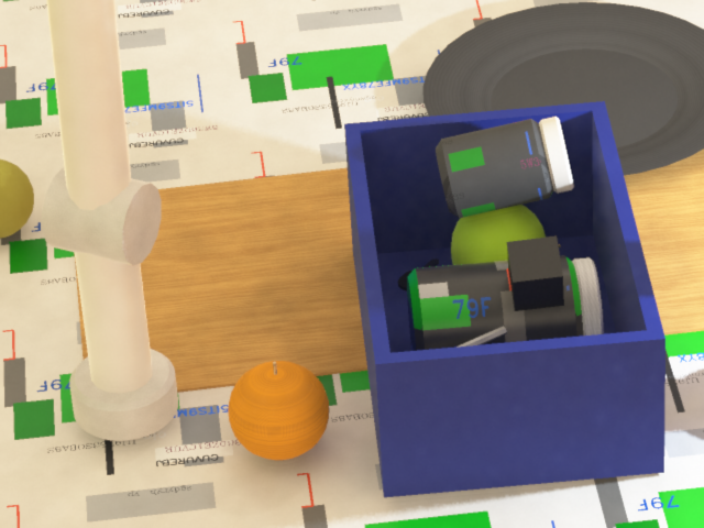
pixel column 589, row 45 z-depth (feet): 8.6
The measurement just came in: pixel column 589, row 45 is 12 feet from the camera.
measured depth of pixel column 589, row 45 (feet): 12
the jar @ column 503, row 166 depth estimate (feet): 10.4
